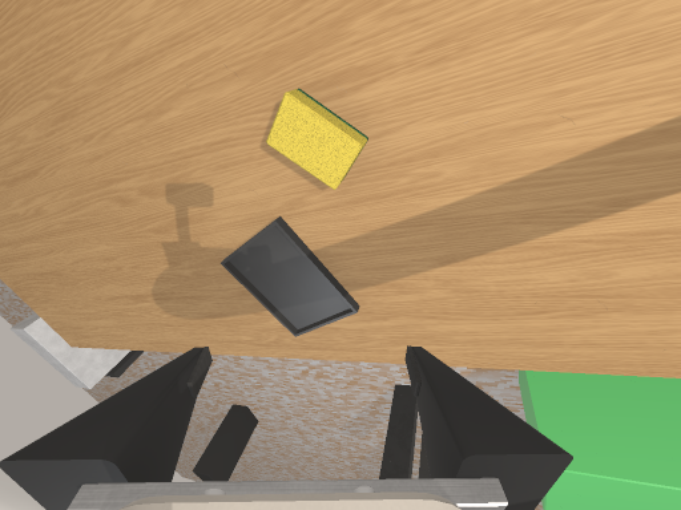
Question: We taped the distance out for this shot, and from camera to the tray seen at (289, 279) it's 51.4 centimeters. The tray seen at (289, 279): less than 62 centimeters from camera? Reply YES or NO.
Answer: YES

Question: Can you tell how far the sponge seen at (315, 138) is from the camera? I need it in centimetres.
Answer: 33.2 centimeters from the camera.

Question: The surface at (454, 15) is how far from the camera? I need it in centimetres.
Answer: The depth is 26.9 centimeters.

